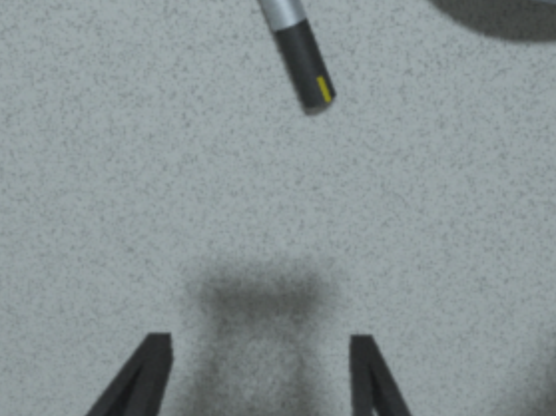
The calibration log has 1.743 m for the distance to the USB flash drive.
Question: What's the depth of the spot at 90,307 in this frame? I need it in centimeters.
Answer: 41.2 centimetres.

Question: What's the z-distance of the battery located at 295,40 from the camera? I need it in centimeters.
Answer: 31.7 centimetres.

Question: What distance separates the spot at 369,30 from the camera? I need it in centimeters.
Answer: 33.1 centimetres.

